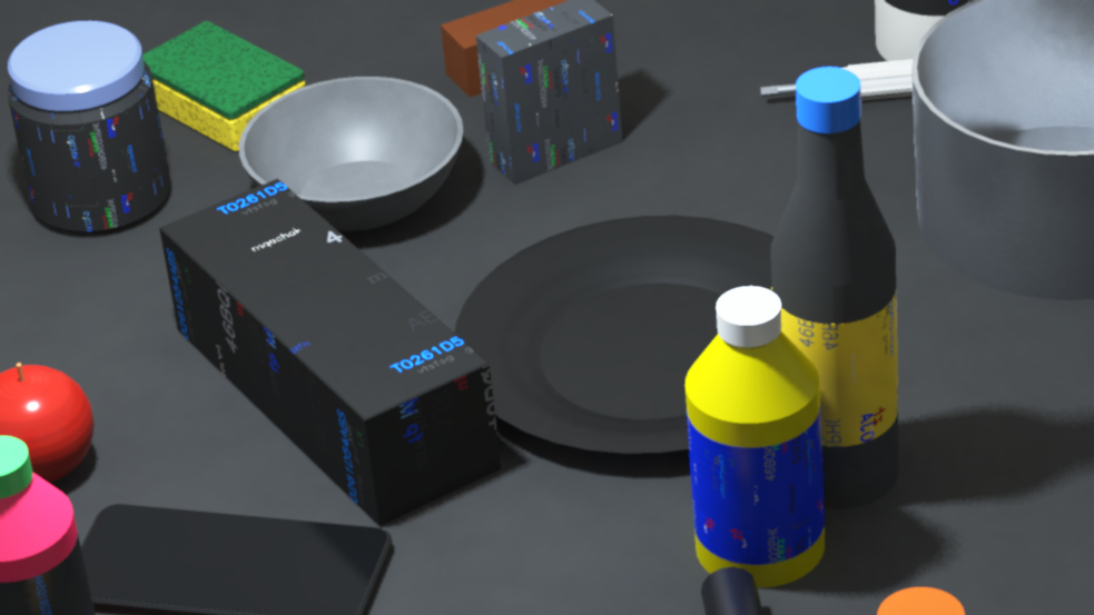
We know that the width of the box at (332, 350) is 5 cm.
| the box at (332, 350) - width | 5 cm |
